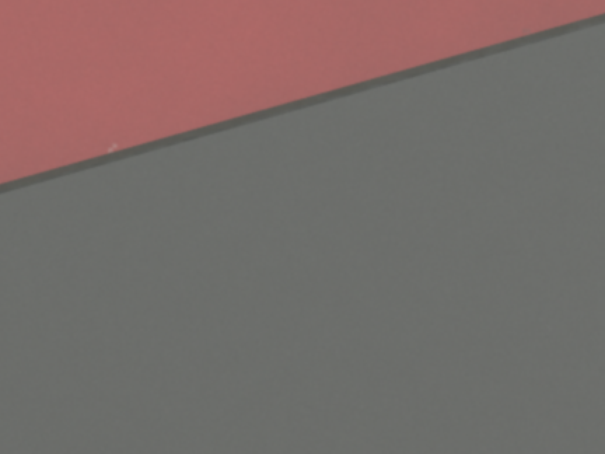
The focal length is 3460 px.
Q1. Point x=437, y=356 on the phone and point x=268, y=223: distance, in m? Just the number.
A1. 0.029

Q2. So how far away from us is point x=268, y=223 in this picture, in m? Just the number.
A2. 0.462

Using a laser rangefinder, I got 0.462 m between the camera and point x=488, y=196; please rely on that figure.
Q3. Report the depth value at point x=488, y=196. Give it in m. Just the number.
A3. 0.462

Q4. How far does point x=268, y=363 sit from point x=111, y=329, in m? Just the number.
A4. 0.021

